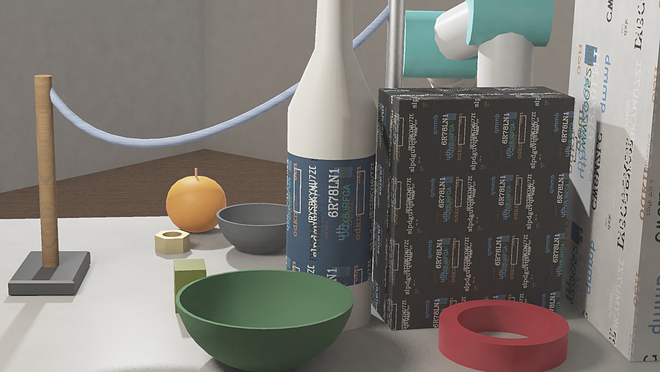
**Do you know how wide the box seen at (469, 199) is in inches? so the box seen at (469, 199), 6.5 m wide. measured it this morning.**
It looks closer to 6.5 inches, so I'd double-check that 6.5 m.

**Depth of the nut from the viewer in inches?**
Somewhere near 43.9 inches.

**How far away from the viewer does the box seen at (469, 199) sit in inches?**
Its depth is about 35.6 inches.

